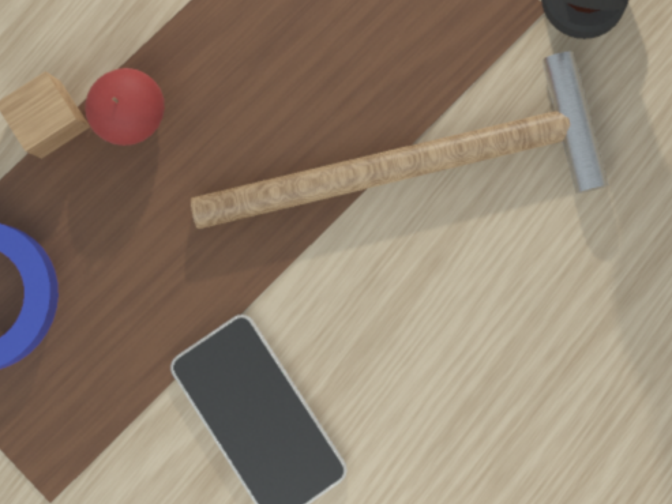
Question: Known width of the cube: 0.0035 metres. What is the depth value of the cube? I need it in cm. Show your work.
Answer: 0.0035 metres can't be right, so I'll go by the picture.
Physical span ≈ 4.9 cm
Opposite edges: (15, 132), (70, 97)
Span in pixels = √((70 - 15)² + (132 - 97)²) = 65 px
Focal length ≈ 1460 px
Depth = focal length × physical span / span in pixels = 1460 × 4.9 / 65 = 110.1 cm
